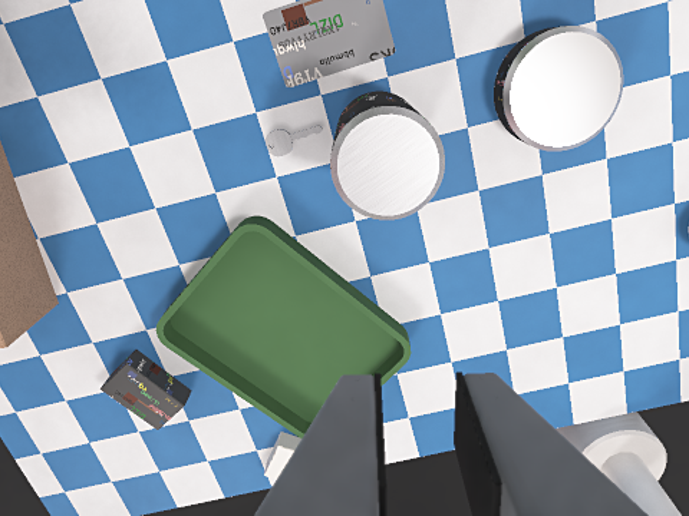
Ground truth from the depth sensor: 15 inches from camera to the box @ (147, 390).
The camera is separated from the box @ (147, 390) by 15 inches.
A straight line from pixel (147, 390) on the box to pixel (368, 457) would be 14 inches long.
